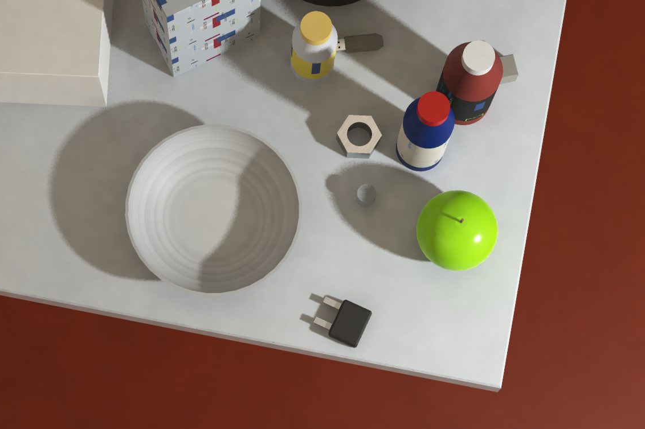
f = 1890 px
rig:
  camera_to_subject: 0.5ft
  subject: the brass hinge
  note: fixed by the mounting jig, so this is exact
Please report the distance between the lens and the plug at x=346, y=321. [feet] Around 6ft.
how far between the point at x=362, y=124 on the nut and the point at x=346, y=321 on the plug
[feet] Around 0.7ft.
